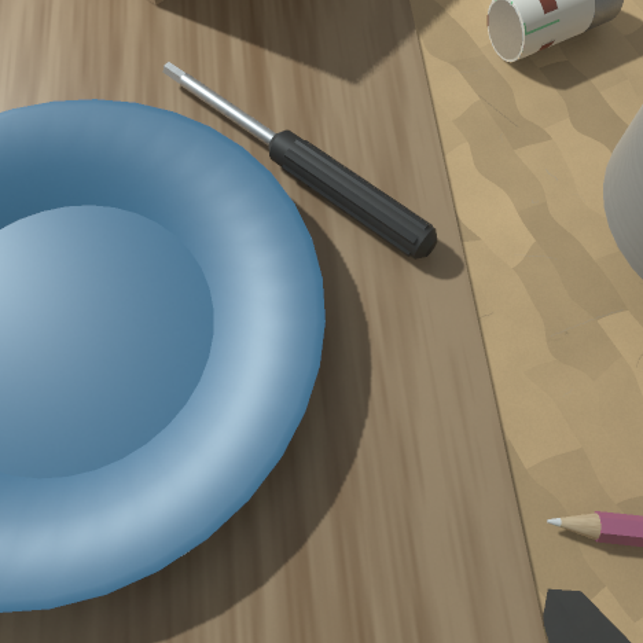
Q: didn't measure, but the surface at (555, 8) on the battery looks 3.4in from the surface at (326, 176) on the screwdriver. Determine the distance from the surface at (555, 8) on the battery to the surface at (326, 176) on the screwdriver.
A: ~4.6in
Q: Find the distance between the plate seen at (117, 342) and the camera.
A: ~8.7in
